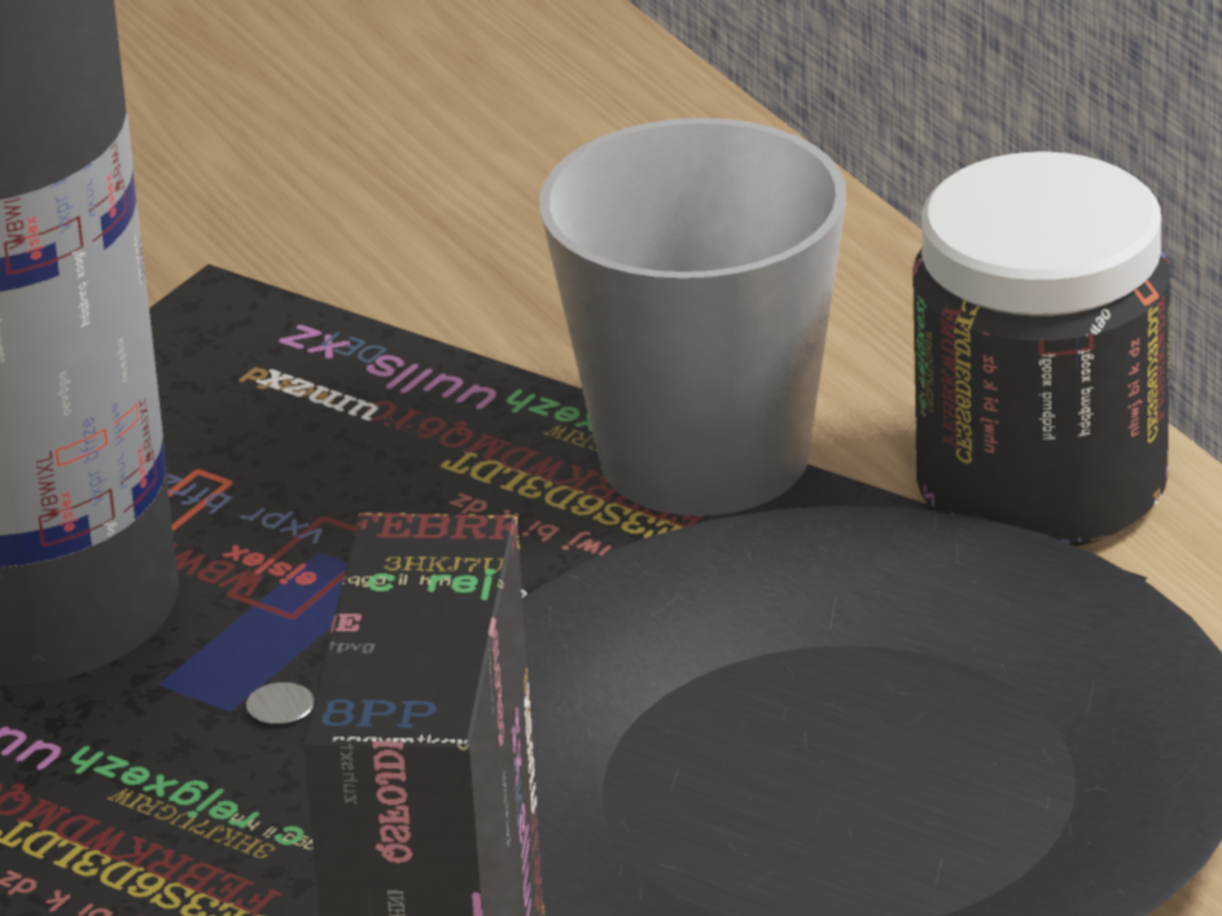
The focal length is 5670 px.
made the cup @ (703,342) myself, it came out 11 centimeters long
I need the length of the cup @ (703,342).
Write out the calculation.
Physical size ≈ 11.0 cm (your figure)
Answer: 11.0 cm
